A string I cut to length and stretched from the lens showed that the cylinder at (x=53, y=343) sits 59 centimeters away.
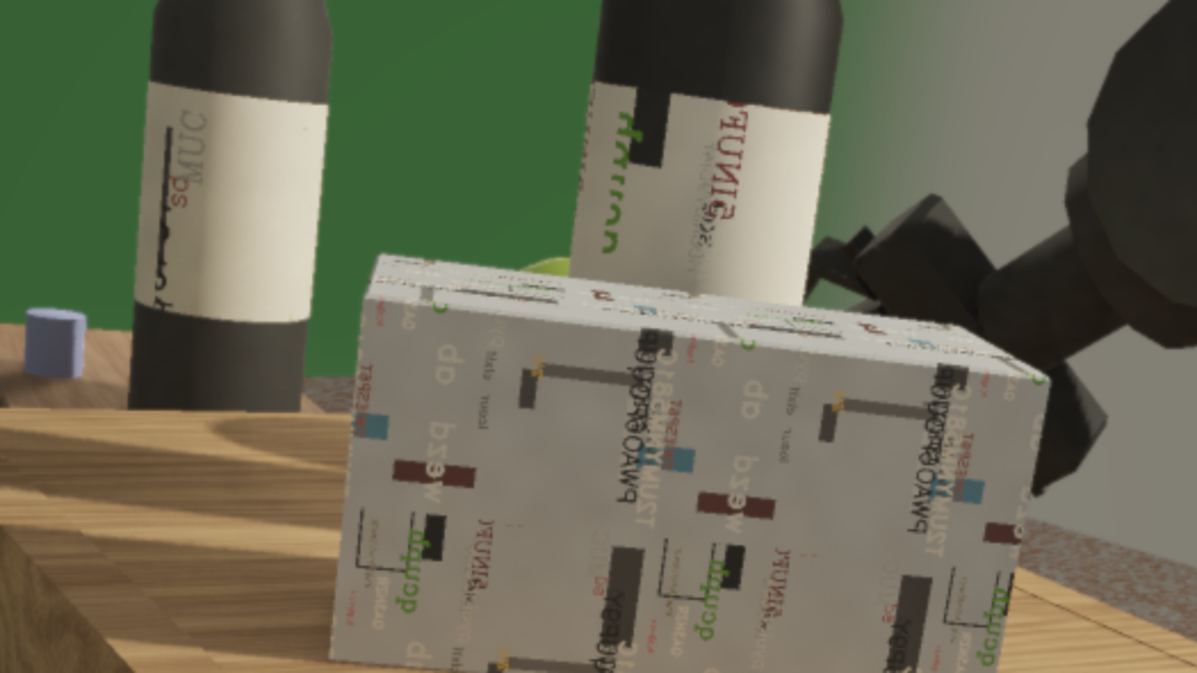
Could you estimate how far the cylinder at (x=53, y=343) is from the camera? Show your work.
Depth = 59.0 cm, as given
So the depth is 59.0 cm.
